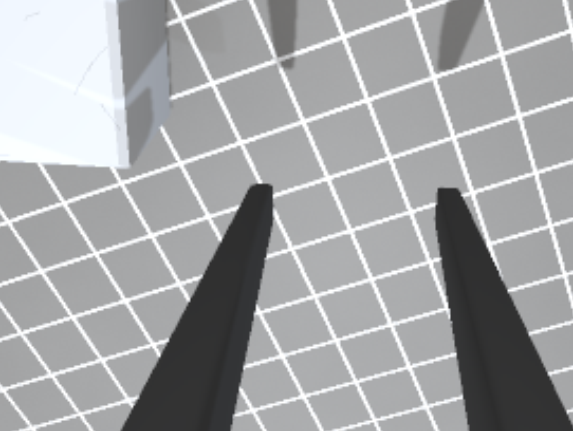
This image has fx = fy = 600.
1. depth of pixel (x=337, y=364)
18.2 cm
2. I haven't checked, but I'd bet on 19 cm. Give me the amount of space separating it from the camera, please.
18.2 cm
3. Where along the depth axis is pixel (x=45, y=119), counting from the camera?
11.5 cm
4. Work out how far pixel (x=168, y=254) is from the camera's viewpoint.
16.7 cm
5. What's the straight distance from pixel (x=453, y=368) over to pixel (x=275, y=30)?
11 cm
